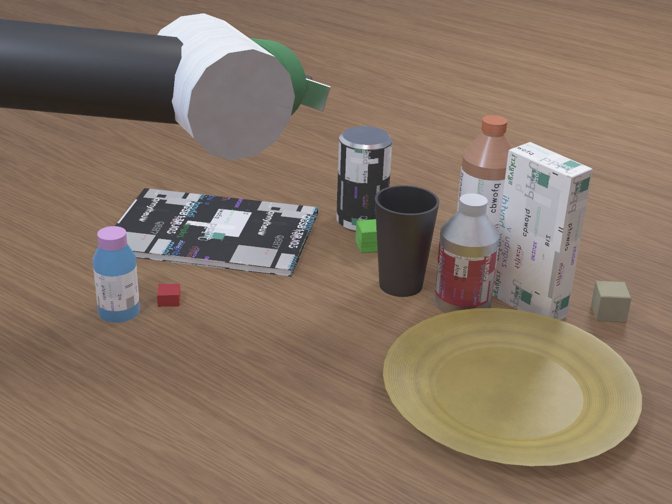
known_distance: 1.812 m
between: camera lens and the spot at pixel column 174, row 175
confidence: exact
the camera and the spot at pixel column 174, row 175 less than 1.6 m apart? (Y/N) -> N.
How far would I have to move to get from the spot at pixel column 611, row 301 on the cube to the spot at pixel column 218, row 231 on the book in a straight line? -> Around 0.613 m.
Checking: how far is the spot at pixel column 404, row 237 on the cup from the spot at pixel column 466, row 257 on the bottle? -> Around 0.093 m.
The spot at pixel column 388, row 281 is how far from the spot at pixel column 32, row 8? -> Around 1.592 m.
